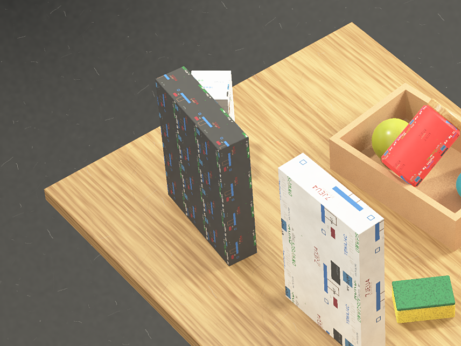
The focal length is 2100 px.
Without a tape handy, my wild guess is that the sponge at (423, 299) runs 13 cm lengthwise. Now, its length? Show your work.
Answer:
Depth ≈ 350.6 cm
Edge pixels: (393, 302), (453, 295)
Span in the image = √((453 - 393)² + (302 - 295)²) = 60 px
Real span = depth × span in the image / focal length = 350.6 × 60 / 2100 = 10.0 cm
